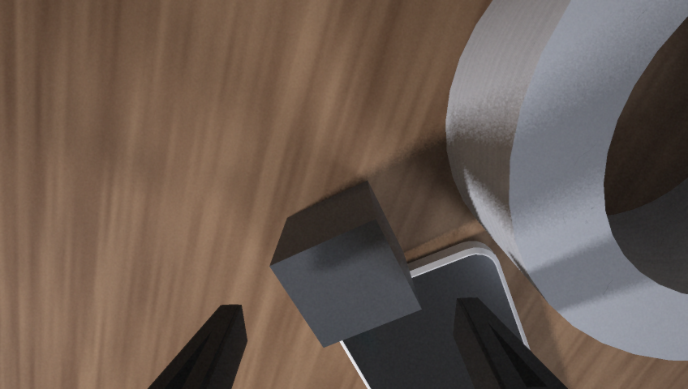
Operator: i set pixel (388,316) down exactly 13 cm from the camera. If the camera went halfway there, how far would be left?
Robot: It works out to 6.5 cm.
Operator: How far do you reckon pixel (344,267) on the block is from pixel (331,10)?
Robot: Straight line: 9.5 cm.
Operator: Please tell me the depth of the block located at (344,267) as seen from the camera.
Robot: The depth is 12.2 cm.
